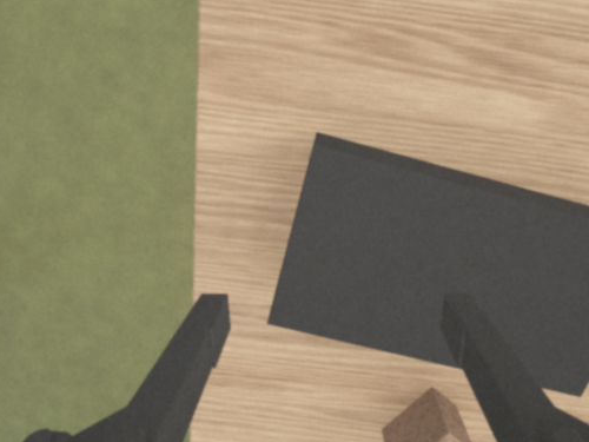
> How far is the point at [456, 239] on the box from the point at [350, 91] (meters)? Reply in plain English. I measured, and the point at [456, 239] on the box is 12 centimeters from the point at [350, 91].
The direct distance between the point at [456, 239] on the box and the point at [350, 91] works out to 0.12 m.
